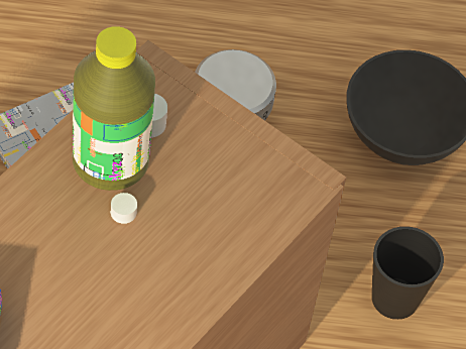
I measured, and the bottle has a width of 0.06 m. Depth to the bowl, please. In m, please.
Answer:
1.8 m
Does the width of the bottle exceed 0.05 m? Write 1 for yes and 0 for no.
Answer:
1
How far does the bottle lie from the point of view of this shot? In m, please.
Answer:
1.32 m
